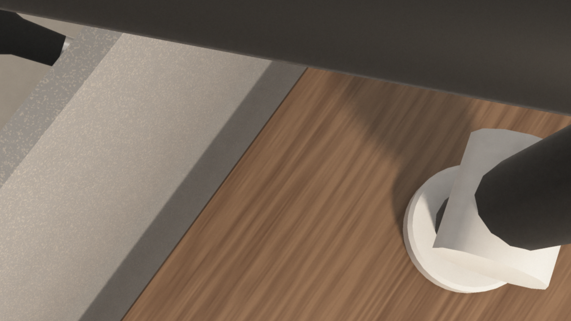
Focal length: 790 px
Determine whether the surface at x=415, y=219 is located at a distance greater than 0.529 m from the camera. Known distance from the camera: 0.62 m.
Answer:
Yes.
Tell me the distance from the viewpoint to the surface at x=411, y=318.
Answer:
Roughly 0.635 m.
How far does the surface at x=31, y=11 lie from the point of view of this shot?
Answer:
Roughly 0.283 m.
